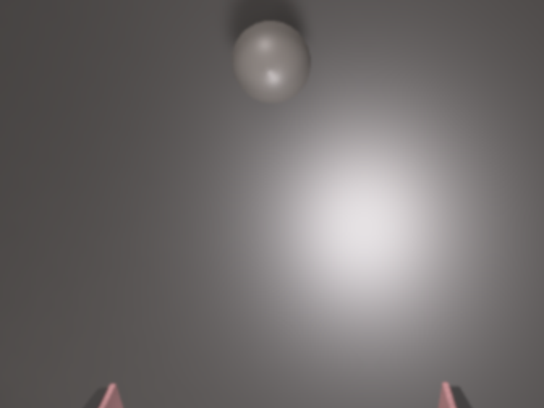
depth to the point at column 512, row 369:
471 mm
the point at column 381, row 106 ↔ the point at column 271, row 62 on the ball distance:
109 mm
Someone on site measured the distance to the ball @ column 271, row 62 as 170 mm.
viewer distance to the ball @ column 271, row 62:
170 mm
